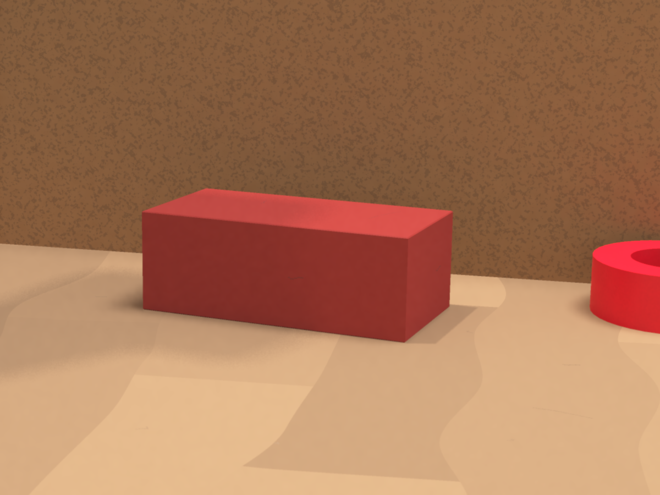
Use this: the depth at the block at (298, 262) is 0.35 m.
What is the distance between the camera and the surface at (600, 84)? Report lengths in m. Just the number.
0.39
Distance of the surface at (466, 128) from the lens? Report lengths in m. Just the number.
0.4
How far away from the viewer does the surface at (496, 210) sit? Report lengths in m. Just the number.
0.41
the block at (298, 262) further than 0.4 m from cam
No.
